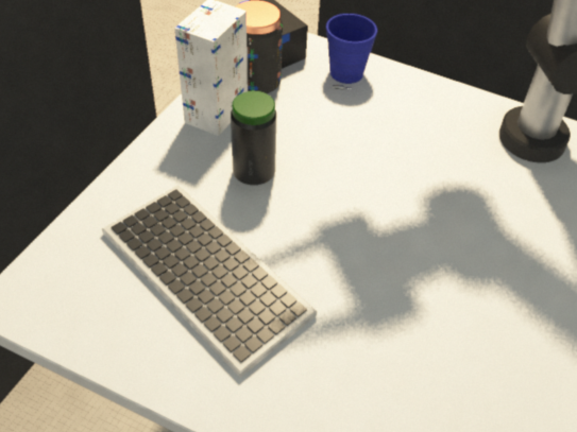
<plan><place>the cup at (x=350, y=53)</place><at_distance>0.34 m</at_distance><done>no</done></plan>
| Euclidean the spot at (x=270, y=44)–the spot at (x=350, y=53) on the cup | 0.146 m. |
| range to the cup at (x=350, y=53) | 1.172 m. |
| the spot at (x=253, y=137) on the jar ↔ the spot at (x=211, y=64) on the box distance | 0.139 m. |
